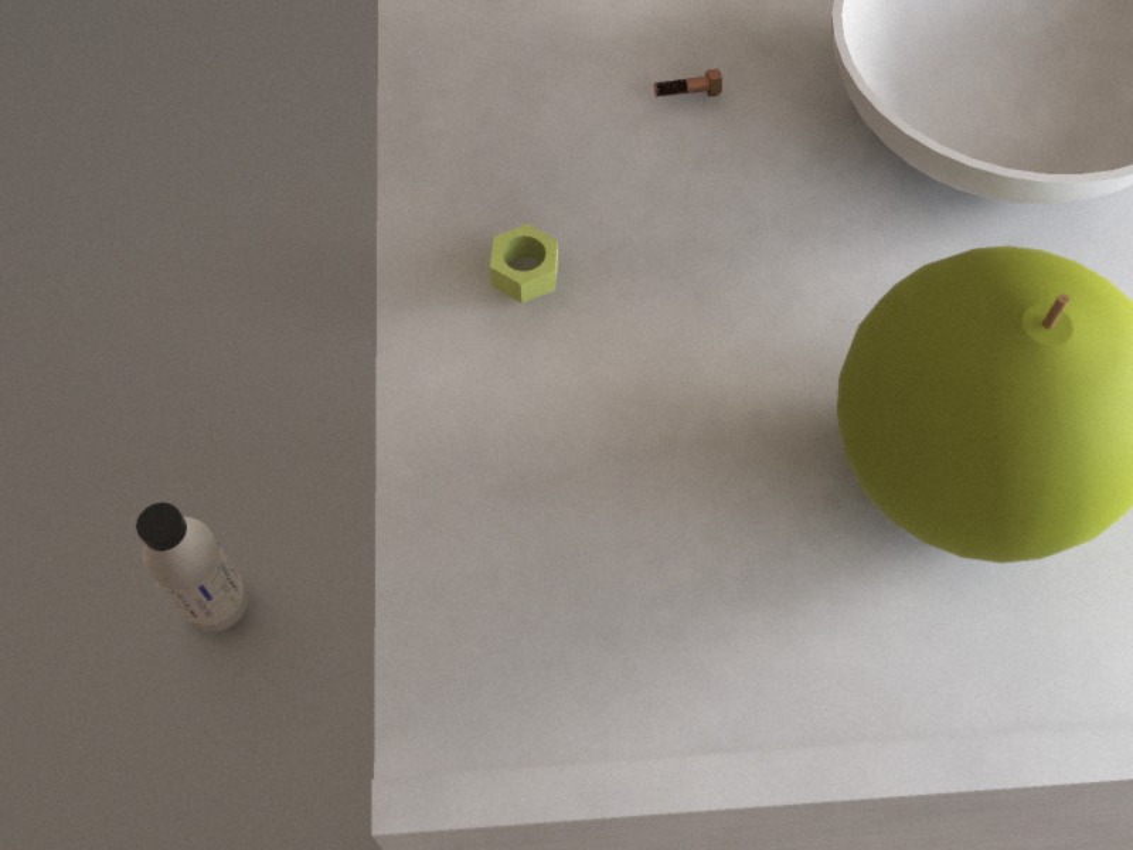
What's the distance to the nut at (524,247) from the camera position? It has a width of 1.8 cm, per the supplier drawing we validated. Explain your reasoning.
Actual size ≈ 1.8 cm, as given
Opposite edges: (490, 263), (557, 263)
Size in the image = 557 − 490 = 67 px
Focal length ≈ 1210 px
Depth = focal length × actual size ÷ size in the image = 1210 × 1.8 ÷ 67 = 32.5 cm
